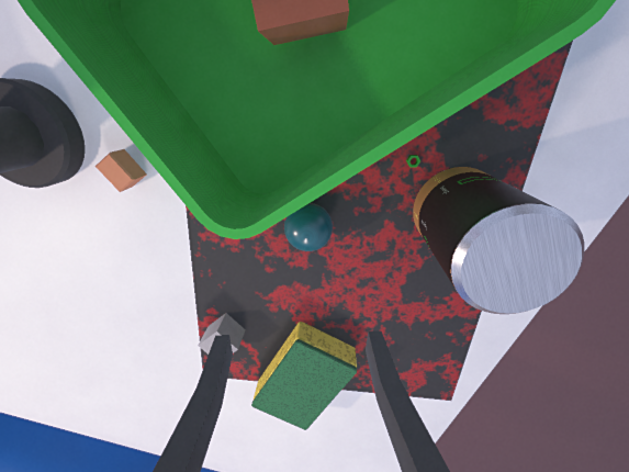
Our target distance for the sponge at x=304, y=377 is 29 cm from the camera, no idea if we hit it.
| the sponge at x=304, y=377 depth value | 33.3 cm |
